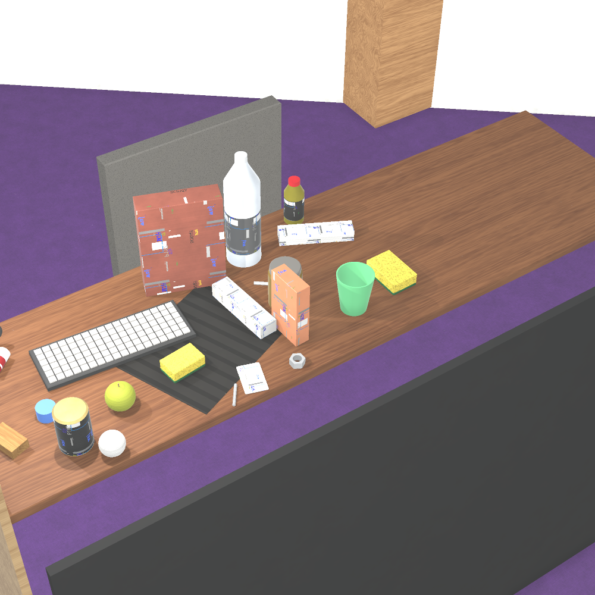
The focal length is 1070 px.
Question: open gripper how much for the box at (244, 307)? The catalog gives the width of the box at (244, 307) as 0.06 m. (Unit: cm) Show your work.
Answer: Actual span = 6.0 cm (your figure)
There's nothing to calculate: the width is 6.0 cm.
